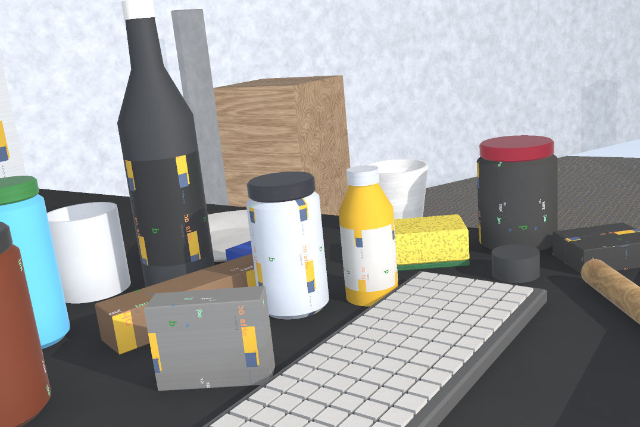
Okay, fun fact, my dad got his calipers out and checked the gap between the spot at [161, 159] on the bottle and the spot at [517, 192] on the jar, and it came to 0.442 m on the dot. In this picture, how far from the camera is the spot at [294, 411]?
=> 0.545 m.
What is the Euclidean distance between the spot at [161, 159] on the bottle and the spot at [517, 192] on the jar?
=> 0.442 m.
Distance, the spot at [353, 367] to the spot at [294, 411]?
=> 0.08 m.
